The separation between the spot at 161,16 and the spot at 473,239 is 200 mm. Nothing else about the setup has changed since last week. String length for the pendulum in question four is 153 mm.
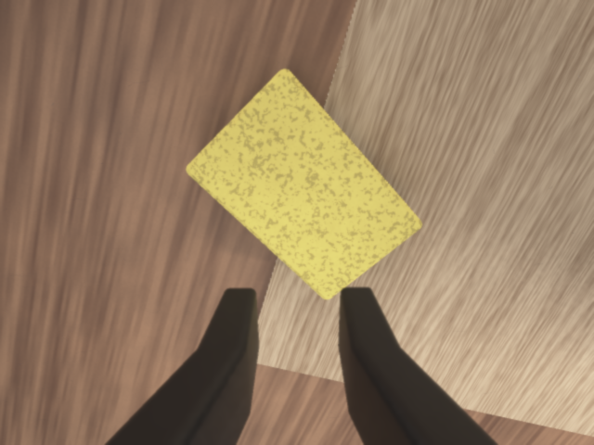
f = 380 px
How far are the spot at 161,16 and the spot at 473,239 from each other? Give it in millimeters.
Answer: 200
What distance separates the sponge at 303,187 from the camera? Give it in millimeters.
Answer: 175
